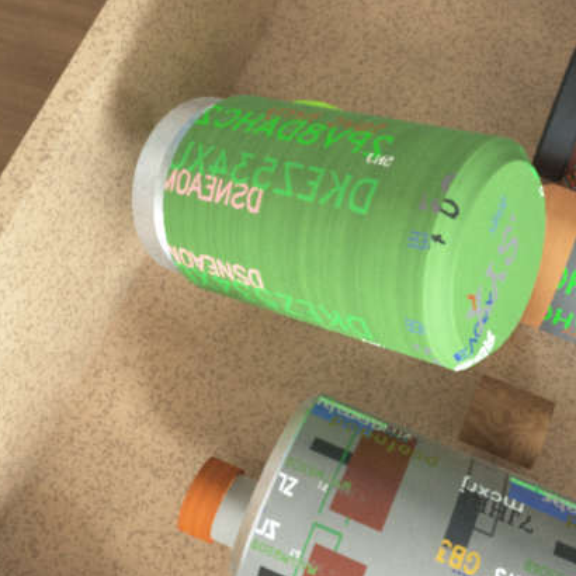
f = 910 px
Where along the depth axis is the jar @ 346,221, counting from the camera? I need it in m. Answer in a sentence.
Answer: The jar @ 346,221 is at a depth of 0.26 m.
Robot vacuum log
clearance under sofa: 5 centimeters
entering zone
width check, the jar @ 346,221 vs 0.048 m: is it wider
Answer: yes
